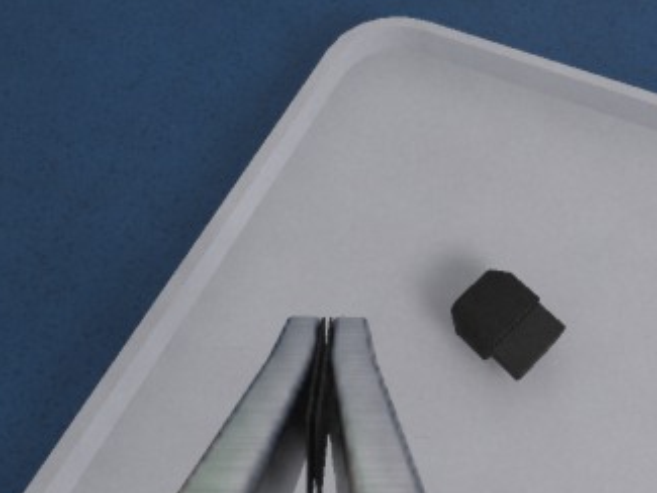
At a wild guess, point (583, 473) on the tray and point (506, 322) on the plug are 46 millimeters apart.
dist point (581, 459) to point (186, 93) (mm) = 219
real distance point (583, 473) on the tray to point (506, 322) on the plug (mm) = 52
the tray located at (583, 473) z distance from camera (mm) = 216
